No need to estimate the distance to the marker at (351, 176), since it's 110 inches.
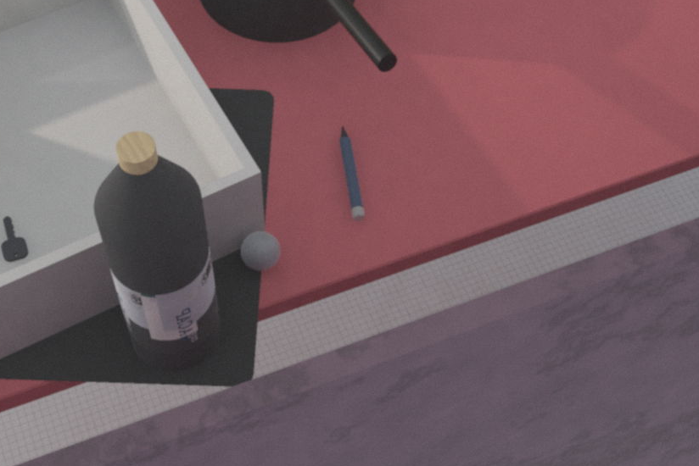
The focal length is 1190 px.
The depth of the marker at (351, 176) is 110 inches.
